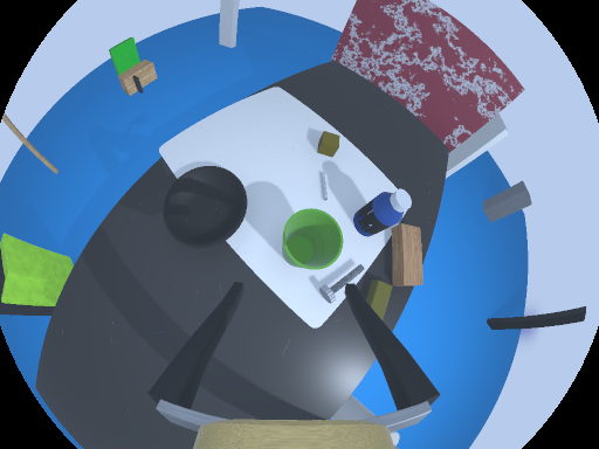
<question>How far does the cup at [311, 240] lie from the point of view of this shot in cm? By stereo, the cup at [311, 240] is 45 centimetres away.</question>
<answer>45 centimetres</answer>
